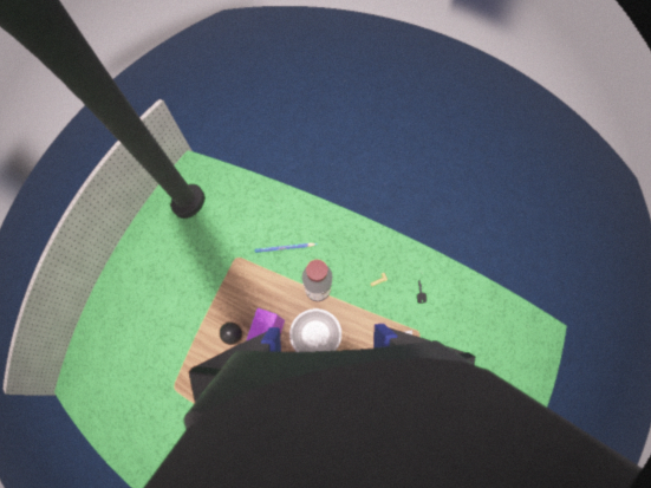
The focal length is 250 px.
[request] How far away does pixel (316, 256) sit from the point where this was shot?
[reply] Approximately 48.4 cm.
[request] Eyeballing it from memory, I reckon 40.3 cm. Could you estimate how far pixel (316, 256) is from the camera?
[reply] 48.4 cm.
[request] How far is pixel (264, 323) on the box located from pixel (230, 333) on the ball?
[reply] It's about 8.6 cm.
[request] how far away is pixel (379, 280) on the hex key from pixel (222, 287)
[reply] I get 30.6 cm.
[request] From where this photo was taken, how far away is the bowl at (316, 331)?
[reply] Looks like 42.4 cm.
